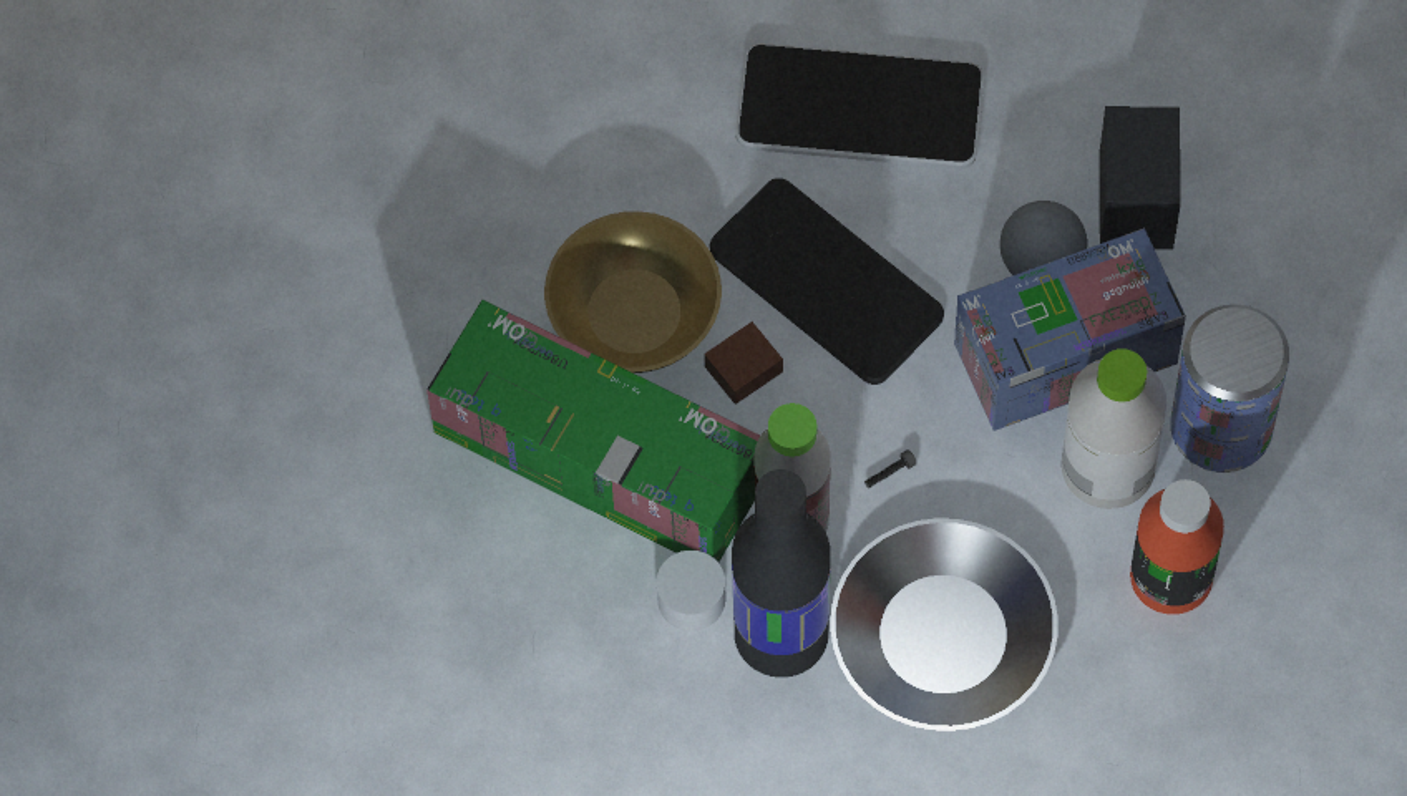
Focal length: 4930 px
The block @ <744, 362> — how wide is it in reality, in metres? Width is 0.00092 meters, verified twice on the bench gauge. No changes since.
That 0.00092 meters doesn't fit this picture. I'd estimate 0.04 meters.

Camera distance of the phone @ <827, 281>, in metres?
3.21 meters.

